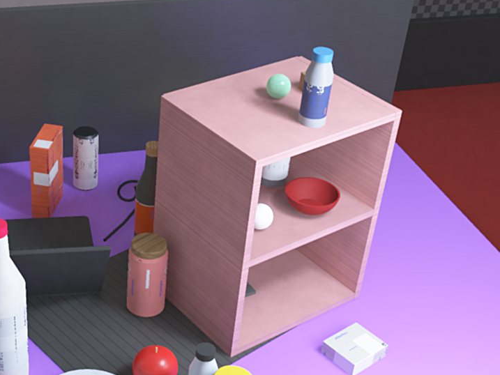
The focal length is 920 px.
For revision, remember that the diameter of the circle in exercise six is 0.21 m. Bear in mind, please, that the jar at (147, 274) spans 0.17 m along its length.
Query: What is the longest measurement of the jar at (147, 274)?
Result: 0.17 m
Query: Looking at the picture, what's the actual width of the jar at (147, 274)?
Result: approximately 0.07 m
